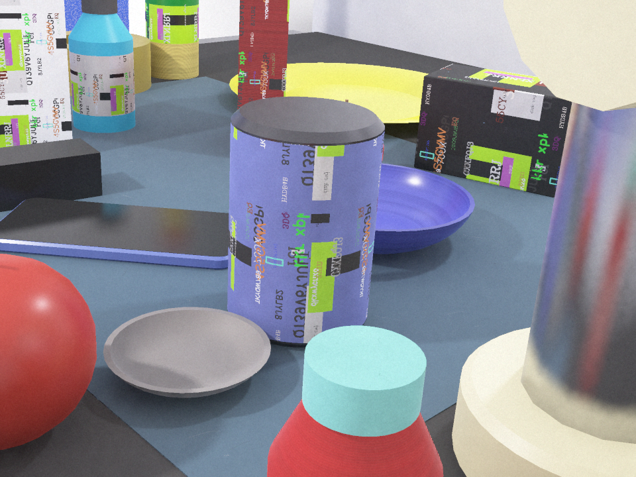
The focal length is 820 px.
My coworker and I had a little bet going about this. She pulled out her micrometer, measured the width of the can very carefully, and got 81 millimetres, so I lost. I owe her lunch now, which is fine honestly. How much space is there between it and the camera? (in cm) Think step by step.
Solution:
Physical span ≈ 8.1 cm (from the question)
Opposite edges: (228, 220), (375, 224)
Apparent span = √((375 - 228)² + (224 - 220)²) = 147 px
Distance = focal length × physical span / apparent span = 820 × 8.1 / 147 = 45.2 cm
